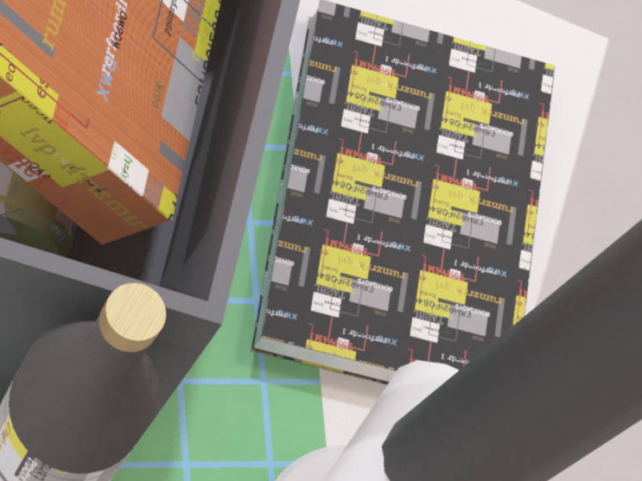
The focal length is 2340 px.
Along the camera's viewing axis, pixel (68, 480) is 1.28 m out.
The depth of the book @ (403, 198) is 1.53 m.
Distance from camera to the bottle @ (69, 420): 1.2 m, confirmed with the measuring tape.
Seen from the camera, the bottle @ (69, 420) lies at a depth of 1.2 m.
